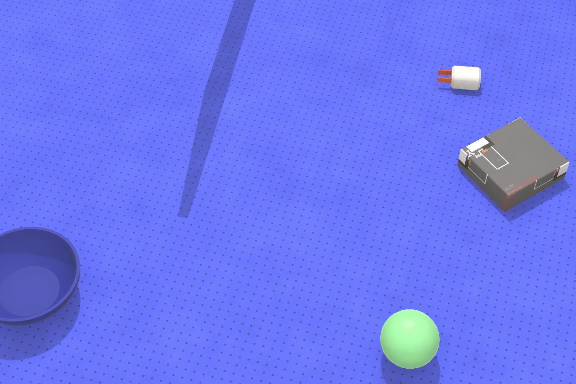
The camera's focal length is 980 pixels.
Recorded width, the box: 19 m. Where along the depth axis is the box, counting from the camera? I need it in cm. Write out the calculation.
19 m can't be right, so I'll go by the picture.
Physical span ~ 8.9 cm
Opposite edges: (476, 184), (548, 143)
Span in the image = sqrt((548 - 476)**2 + (184 - 143)**2) = 83 px
Depth = focal length * physical span / span in the image = 980 * 8.9 / 83 = 105.1 cm
